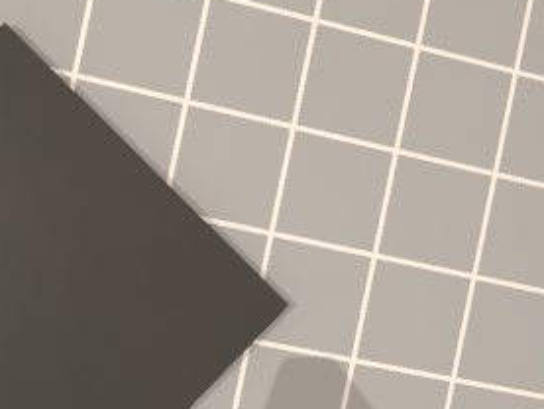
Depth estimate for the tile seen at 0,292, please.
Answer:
approx. 171 mm
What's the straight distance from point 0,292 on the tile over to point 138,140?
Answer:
approx. 44 mm
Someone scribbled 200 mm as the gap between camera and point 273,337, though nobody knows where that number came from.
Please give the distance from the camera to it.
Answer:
approx. 183 mm
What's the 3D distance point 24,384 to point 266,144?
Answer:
approx. 74 mm
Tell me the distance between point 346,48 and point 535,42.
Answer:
approx. 46 mm
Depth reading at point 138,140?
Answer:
approx. 180 mm
